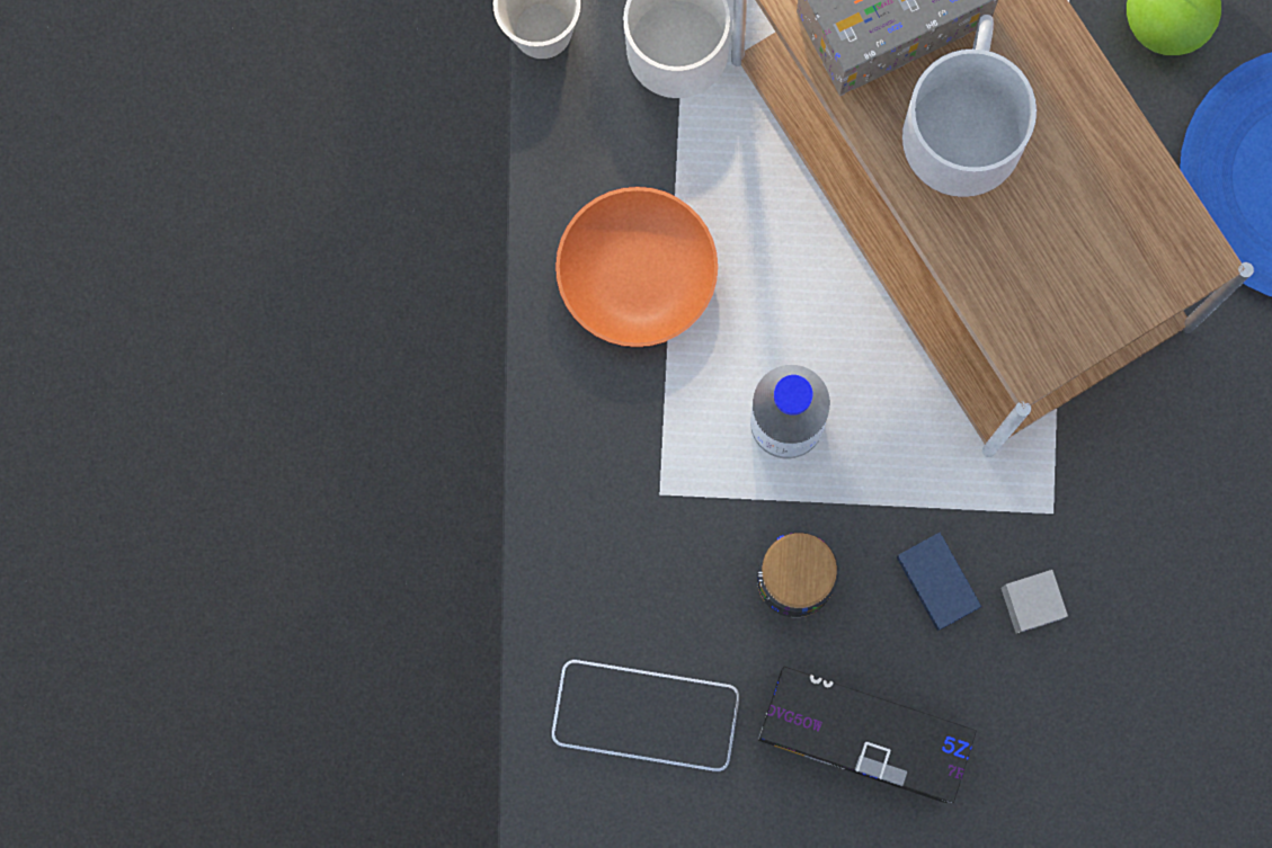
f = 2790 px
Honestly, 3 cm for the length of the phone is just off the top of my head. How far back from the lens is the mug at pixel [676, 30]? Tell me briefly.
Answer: About 236 cm.
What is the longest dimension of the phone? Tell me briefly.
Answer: Approximately 15 cm.
